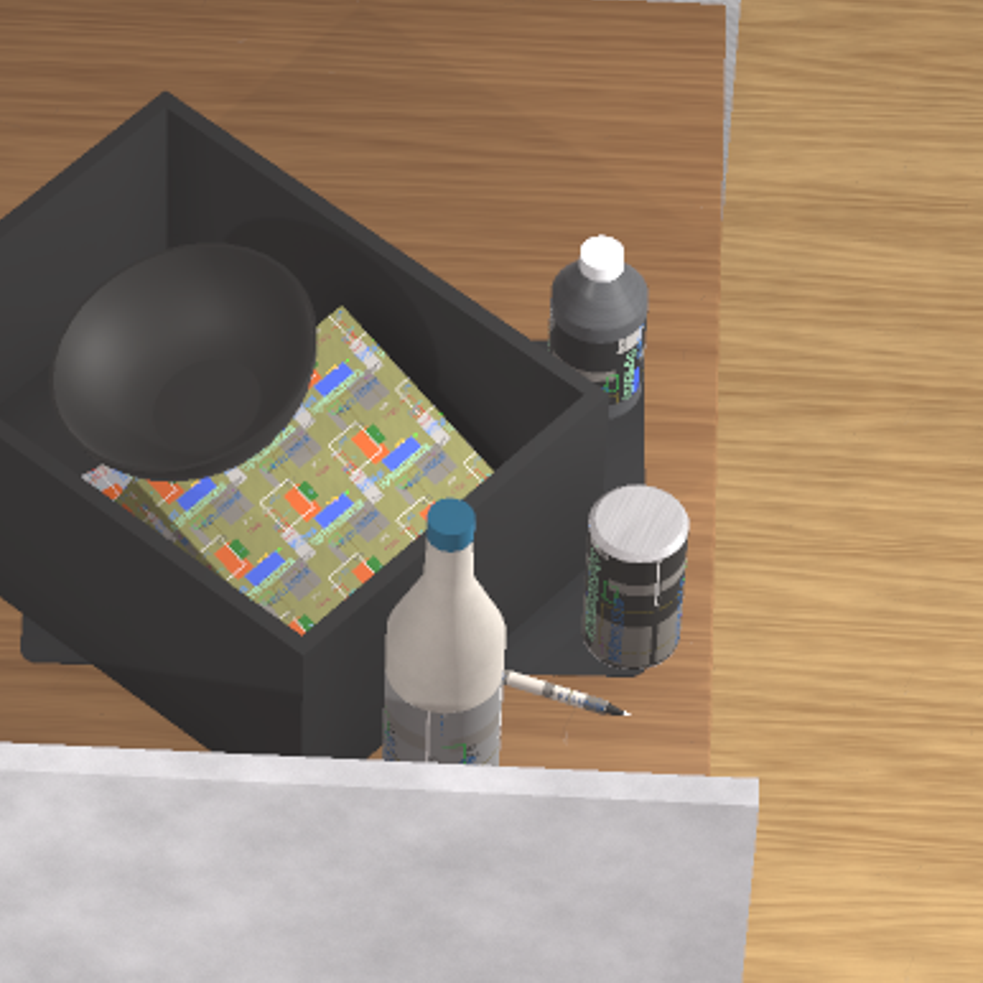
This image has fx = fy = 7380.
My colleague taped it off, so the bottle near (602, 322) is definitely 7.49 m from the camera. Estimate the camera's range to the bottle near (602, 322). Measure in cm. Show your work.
Depth = 749.0 cm, as given
Answer: 749.0 cm
